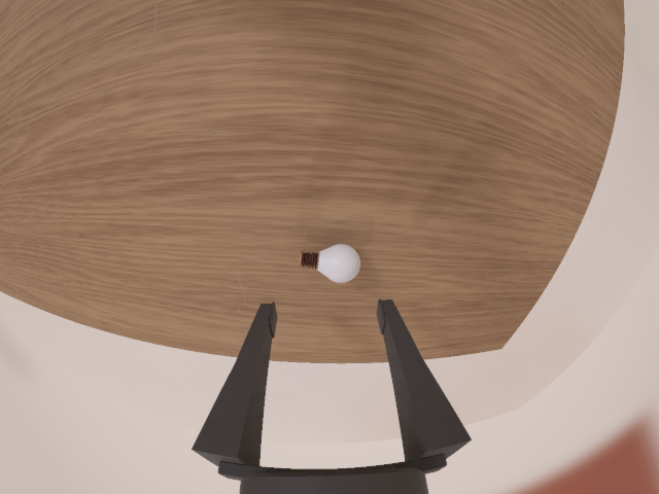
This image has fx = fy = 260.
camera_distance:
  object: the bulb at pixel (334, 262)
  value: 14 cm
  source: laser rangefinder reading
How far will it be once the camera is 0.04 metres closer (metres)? That comes to 0.1 metres.
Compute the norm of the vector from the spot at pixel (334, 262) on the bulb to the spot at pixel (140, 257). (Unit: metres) Measured point to point, the spot at pixel (334, 262) on the bulb and the spot at pixel (140, 257) are 0.142 metres apart.
